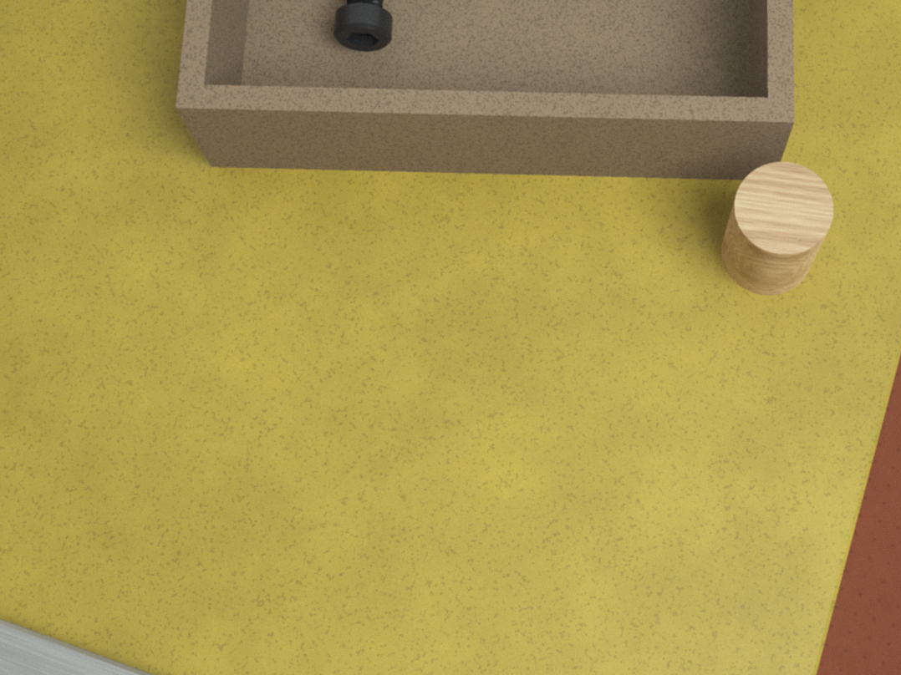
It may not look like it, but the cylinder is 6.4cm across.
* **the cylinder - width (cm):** 6.4
